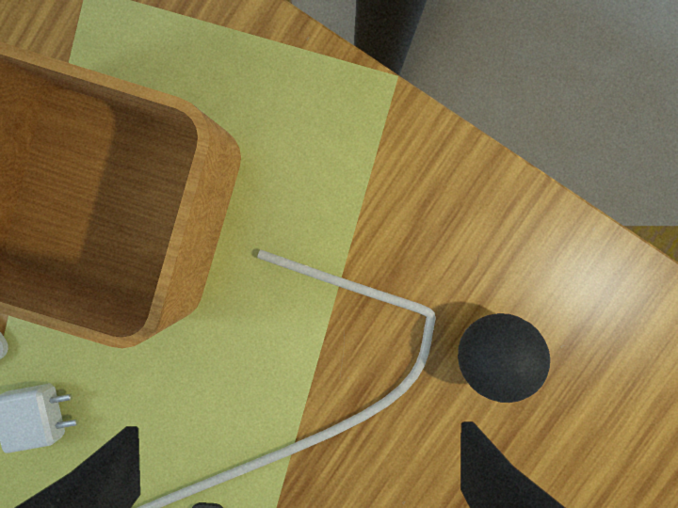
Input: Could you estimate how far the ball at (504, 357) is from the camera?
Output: 285 mm
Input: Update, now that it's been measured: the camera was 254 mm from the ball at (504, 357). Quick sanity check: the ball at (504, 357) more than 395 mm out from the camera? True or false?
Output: False
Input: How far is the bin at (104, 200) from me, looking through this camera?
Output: 298 mm
